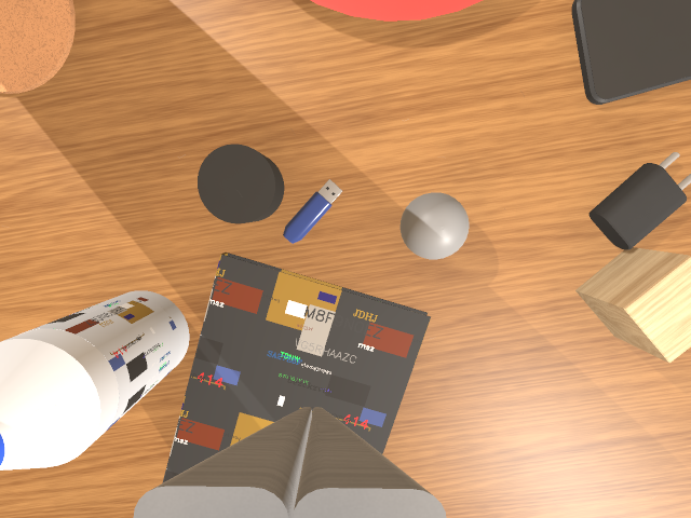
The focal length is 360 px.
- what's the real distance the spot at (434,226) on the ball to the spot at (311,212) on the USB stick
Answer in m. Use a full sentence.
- The segment joining the spot at (434,226) on the ball and the spot at (311,212) on the USB stick has a length of 0.082 m.
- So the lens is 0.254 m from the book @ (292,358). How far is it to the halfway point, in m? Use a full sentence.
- It works out to 0.127 m.
